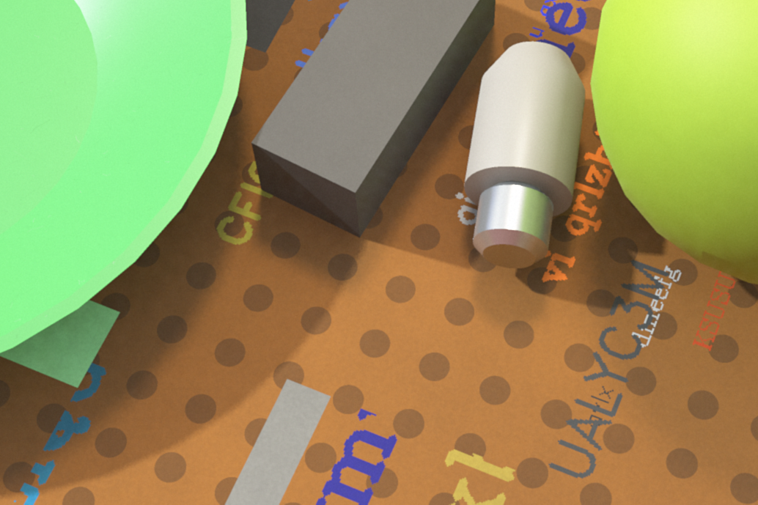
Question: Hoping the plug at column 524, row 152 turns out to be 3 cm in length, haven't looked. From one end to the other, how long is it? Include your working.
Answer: Distance ~ 31.1 cm
Endpoints: (506, 266), (542, 42)
Apparent size = sqrt((542 - 506)**2 + (266 - 42)**2) = 227 px
Focal length ~ 1570 px
Physical size = distance * apparent size / focal length = 31.1 * 227 / 1570 = 4.5 cm
